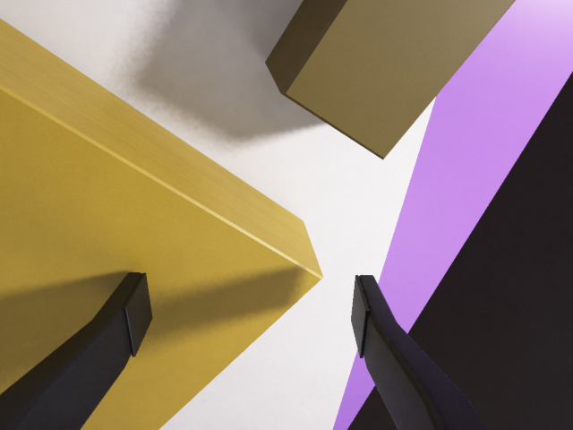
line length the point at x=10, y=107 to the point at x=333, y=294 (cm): 17.7
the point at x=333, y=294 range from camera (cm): 23.3
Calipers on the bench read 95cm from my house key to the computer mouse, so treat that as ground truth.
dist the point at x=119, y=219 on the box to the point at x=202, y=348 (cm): 7.3
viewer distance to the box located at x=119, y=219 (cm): 13.5
